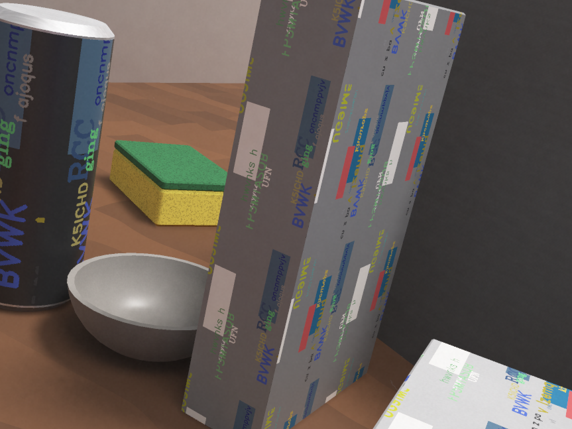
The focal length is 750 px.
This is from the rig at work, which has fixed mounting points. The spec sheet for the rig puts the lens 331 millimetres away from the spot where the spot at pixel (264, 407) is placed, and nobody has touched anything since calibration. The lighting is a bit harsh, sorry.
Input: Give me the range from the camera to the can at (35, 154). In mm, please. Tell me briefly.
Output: The camera is 388 millimetres from the can at (35, 154).
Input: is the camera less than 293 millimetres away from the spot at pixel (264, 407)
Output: No
